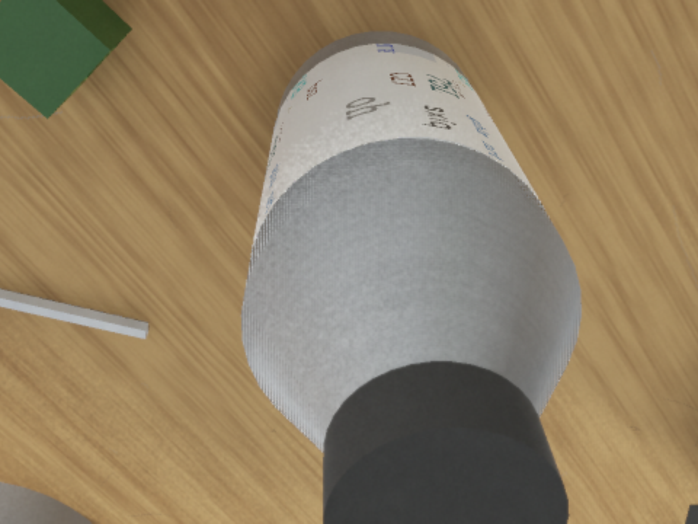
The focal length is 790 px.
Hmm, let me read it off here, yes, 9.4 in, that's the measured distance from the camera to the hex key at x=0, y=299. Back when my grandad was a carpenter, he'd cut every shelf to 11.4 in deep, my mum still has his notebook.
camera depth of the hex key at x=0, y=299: 9.4 in
